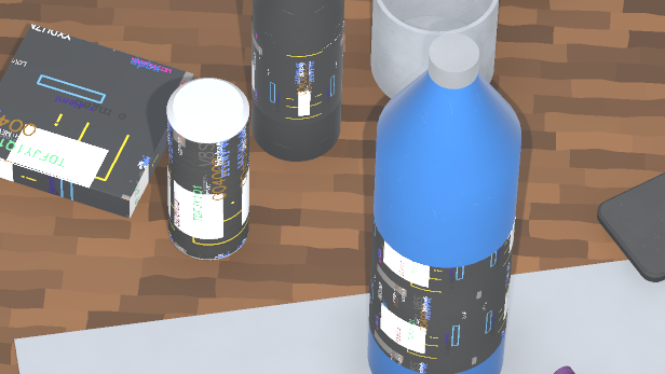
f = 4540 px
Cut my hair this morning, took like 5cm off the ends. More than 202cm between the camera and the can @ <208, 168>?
yes
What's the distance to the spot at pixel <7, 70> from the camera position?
305cm
